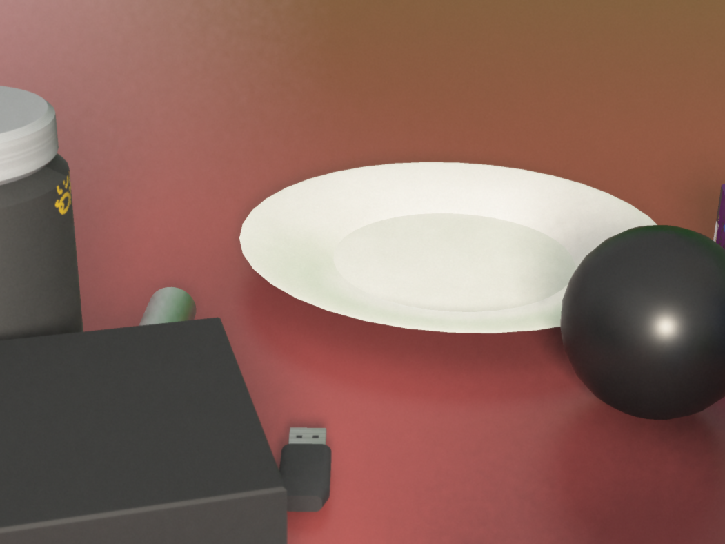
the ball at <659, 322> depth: 15 inches
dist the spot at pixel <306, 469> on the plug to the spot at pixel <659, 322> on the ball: 5 inches
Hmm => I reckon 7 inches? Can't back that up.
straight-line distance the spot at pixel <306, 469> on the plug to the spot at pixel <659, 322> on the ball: 5 inches
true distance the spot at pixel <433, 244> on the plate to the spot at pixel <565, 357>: 4 inches
